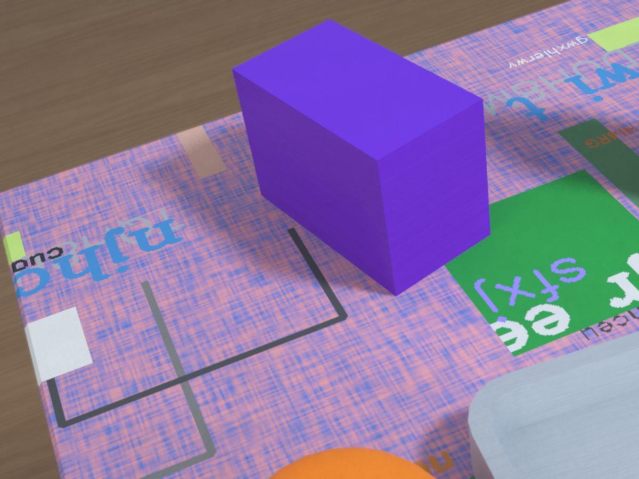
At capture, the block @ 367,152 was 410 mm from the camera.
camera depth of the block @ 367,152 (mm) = 410
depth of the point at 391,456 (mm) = 313
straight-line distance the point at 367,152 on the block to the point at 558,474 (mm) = 139
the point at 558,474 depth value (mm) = 368
